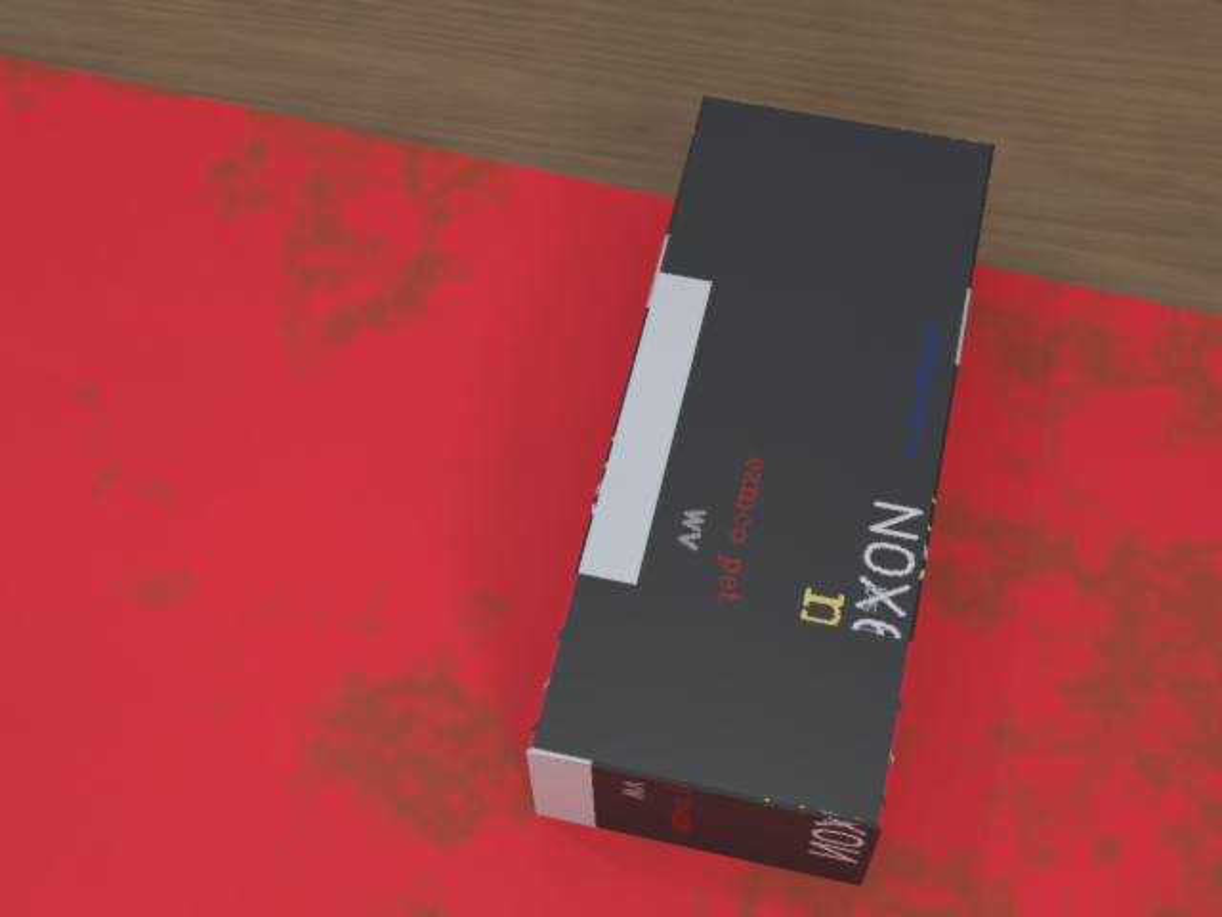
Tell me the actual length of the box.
6.6 in
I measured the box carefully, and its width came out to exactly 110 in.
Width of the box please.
About 2.6 in, going by the photo. Is 110 in a typo?
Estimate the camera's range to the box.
14.4 in
